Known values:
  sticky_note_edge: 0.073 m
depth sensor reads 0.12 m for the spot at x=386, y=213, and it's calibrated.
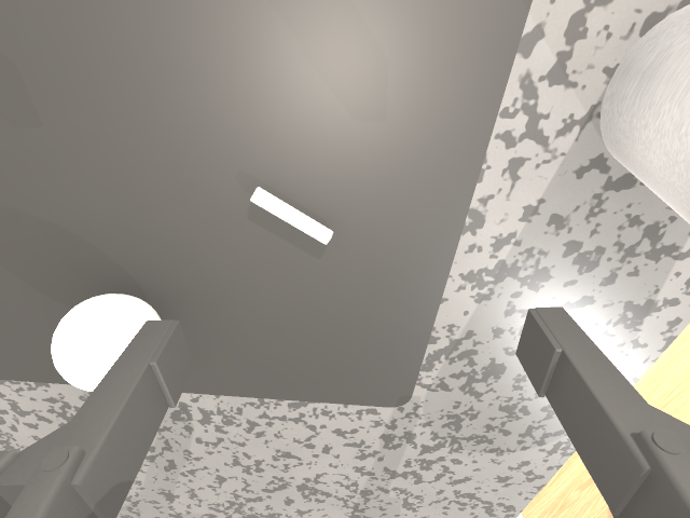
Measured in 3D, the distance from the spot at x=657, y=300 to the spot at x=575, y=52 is 0.1 m.
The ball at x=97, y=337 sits 0.114 m from the camera.
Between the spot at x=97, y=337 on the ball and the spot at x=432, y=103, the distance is 0.122 m.
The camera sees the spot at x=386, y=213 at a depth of 0.12 m.
